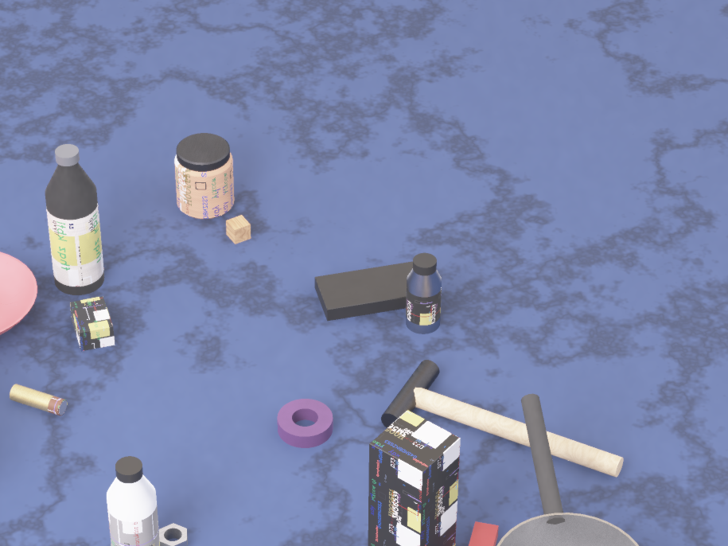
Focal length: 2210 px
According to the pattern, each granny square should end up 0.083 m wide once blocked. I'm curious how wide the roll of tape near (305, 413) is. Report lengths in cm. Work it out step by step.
Distance from the camera ≈ 267.4 cm
Edges: (278, 423), (332, 423)
Size in pixels = 332 − 278 = 54 px
Actual size = distance from the camera × size in pixels ÷ focal length = 267.4 × 54 ÷ 2210 = 6.5 cm
